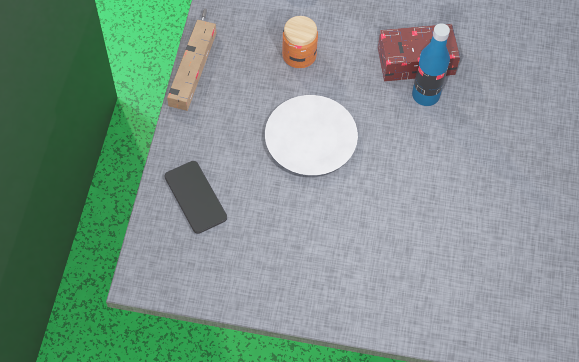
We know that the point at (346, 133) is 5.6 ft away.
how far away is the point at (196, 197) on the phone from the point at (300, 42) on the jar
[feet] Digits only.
1
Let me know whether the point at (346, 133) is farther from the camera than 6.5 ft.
no
